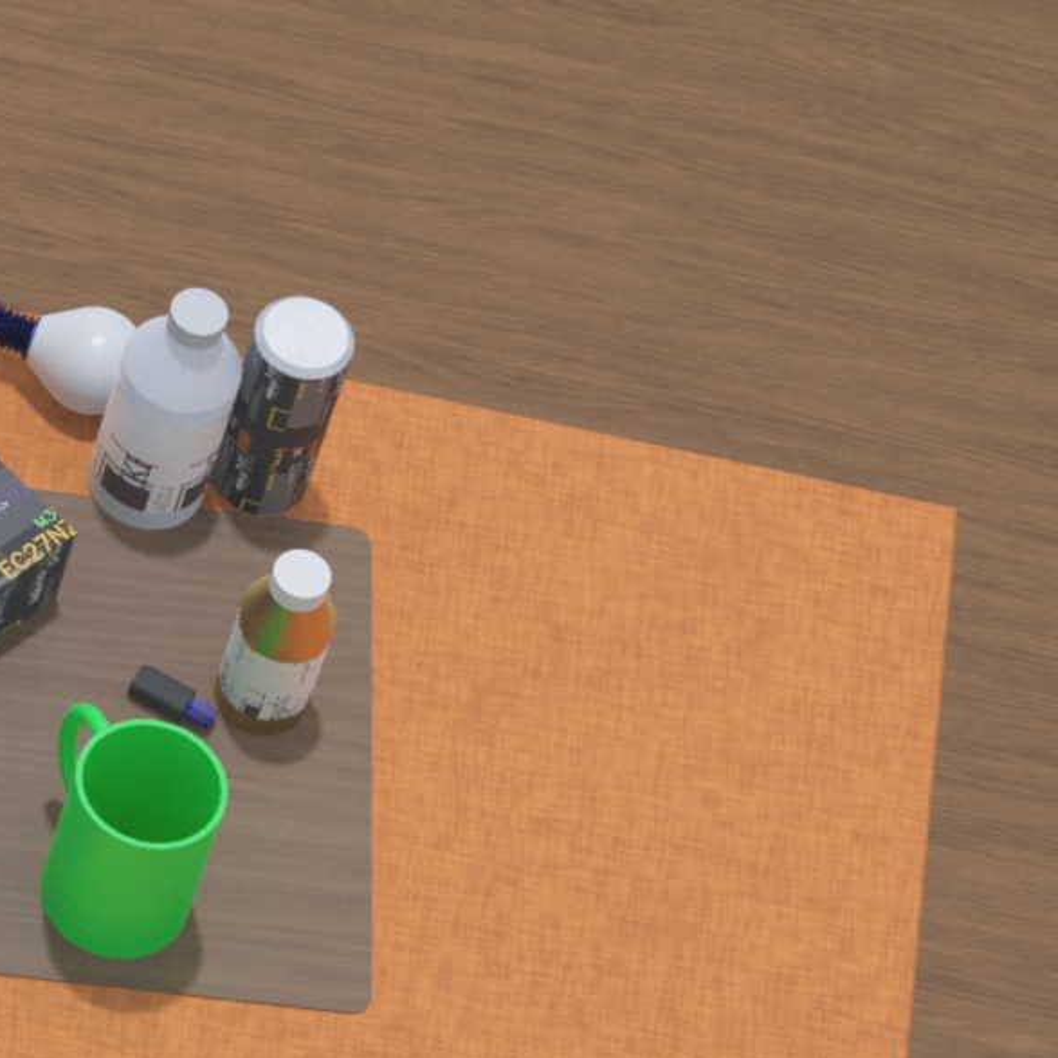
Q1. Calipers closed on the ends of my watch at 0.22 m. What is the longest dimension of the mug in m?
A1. 0.12 m.

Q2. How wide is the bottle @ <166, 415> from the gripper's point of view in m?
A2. 0.06 m.

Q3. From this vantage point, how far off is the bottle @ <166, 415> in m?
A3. 4.85 m.

